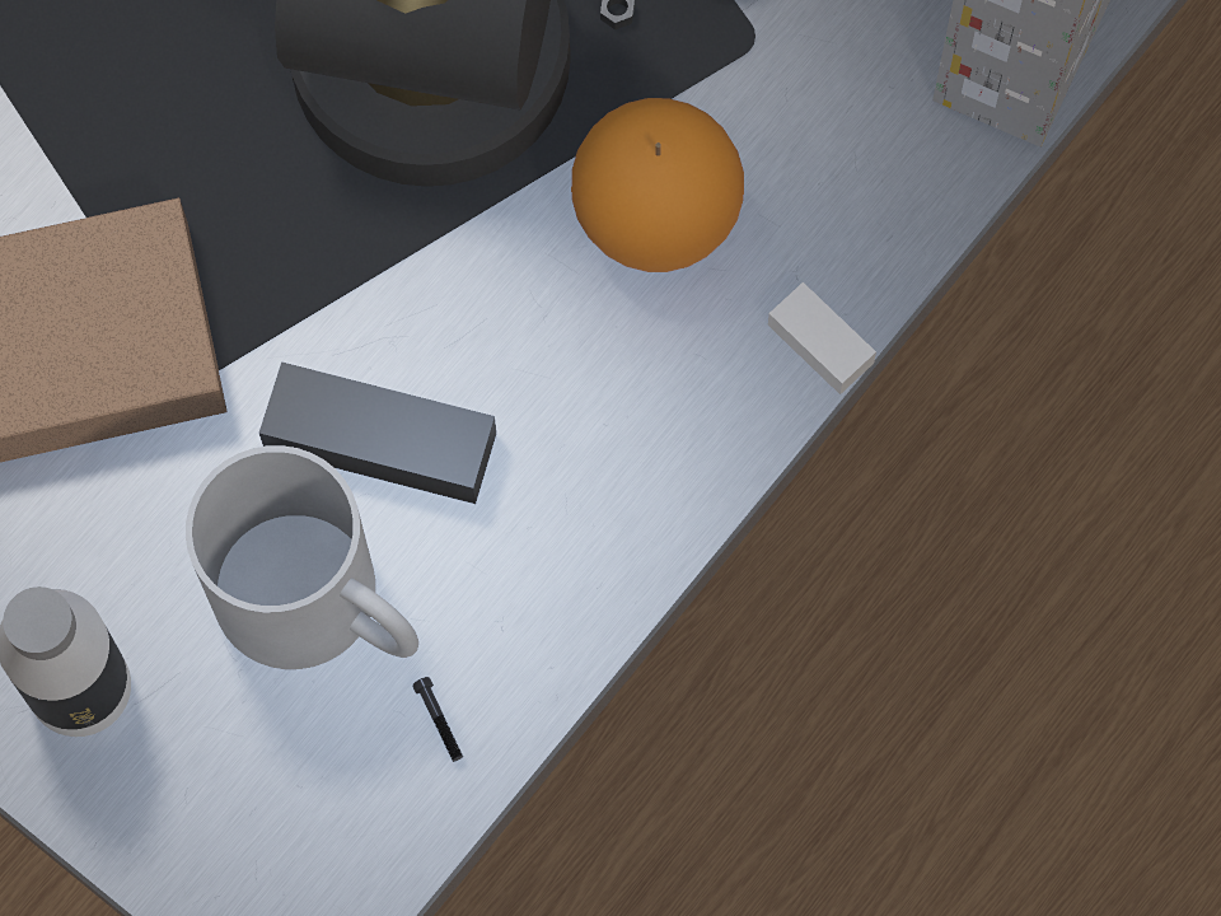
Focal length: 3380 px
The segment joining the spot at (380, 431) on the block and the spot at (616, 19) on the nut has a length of 0.25 metres.
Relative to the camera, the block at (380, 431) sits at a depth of 1.61 metres.
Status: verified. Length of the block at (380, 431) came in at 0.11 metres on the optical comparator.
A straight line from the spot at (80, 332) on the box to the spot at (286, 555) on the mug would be 0.15 metres long.
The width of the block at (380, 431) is 0.04 metres.
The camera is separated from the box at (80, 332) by 1.64 metres.
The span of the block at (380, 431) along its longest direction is 0.11 metres.
